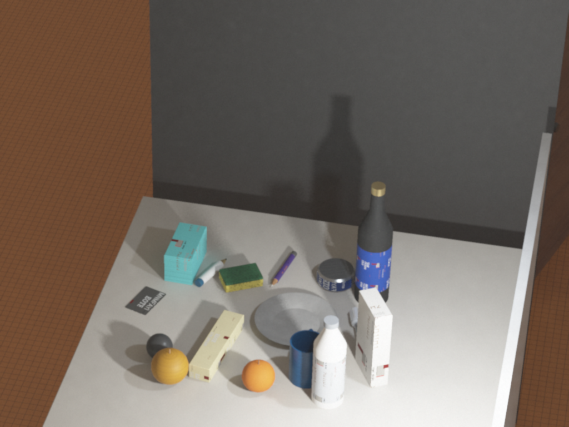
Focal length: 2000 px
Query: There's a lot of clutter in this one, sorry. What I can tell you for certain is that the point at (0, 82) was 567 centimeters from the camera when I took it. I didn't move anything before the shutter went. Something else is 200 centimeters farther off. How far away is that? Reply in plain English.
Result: That would be 767 centimeters.
